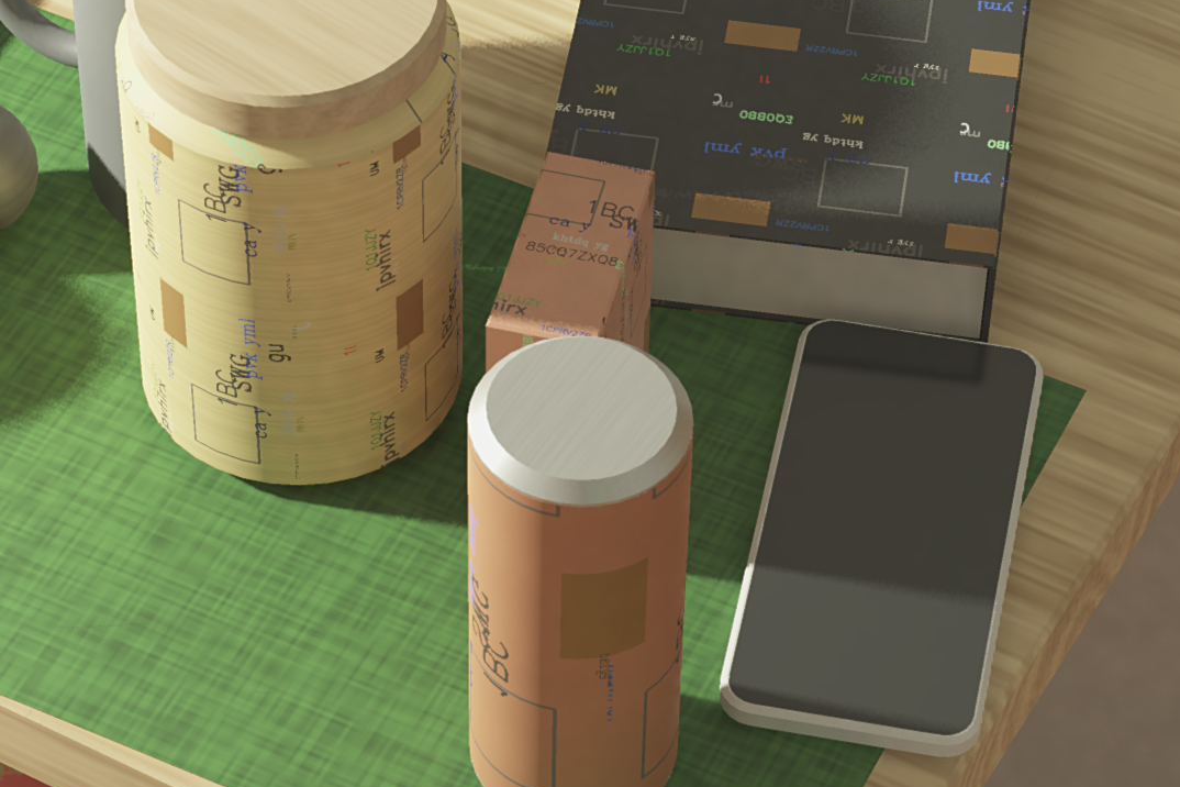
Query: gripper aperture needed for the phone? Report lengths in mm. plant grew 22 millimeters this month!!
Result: ~68 millimeters
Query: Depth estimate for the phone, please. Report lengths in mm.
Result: ~1224 millimeters
